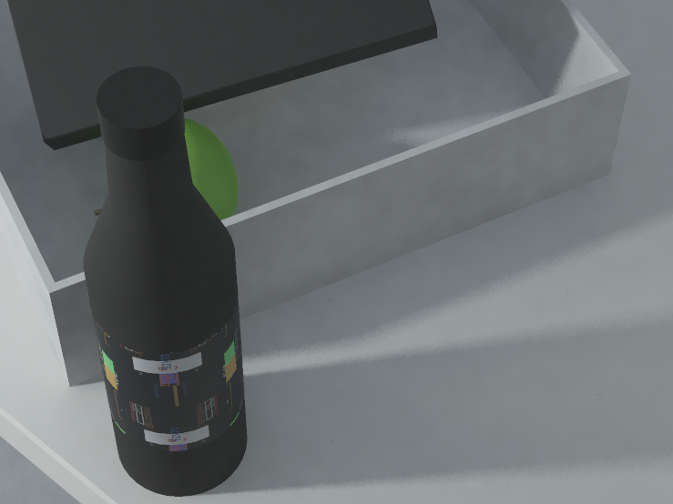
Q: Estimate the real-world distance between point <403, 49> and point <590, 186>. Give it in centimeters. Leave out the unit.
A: 13.5
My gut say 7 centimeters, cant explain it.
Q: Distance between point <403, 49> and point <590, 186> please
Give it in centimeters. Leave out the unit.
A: 13.5
